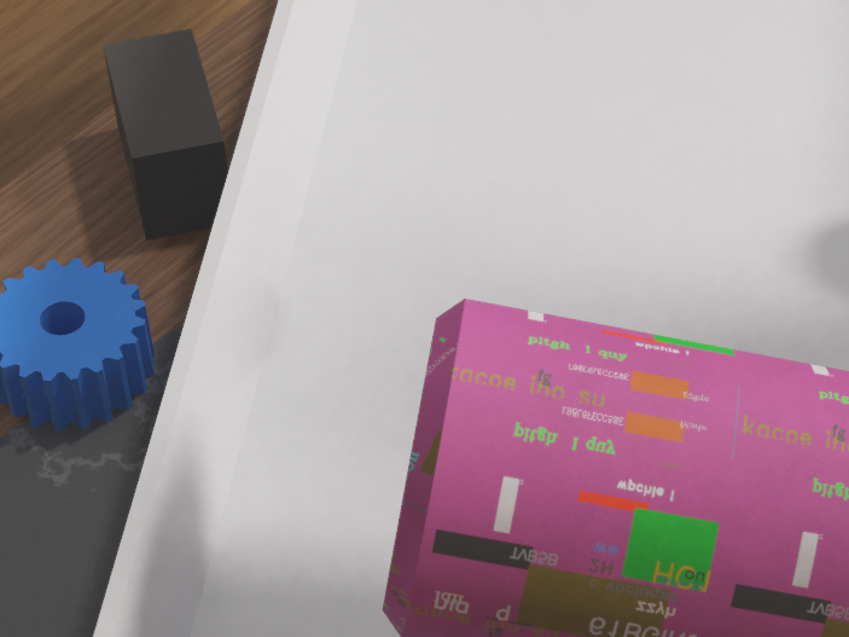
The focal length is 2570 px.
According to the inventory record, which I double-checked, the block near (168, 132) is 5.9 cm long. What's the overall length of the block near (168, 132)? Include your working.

Actual span = 5.9 cm, as given
So the length is 5.9 cm.
